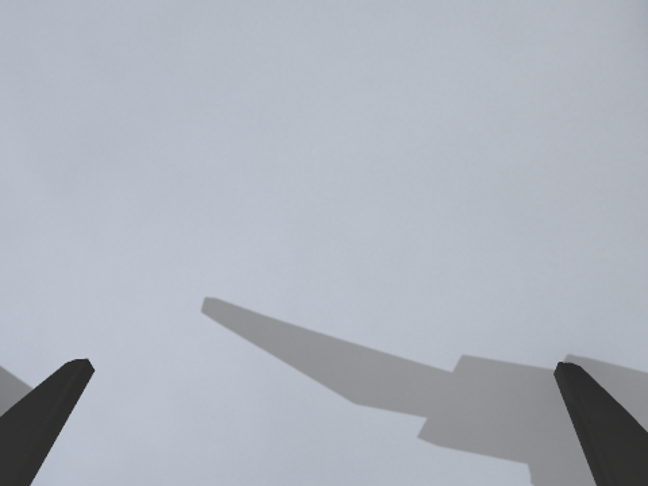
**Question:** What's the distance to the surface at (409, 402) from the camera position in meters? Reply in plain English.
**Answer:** The depth is 0.114 m.

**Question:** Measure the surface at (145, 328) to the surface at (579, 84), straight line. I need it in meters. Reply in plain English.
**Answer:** 0.126 m or so.

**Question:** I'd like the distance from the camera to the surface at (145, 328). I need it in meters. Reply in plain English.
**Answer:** The camera is 0.135 m from the surface at (145, 328).

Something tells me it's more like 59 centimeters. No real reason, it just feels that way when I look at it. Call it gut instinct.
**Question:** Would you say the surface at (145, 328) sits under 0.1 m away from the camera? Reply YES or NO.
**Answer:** NO.

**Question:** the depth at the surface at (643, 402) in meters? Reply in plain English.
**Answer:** About 0.096 m.

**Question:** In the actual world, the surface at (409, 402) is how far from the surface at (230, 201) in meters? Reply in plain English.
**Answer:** Around 0.069 m.

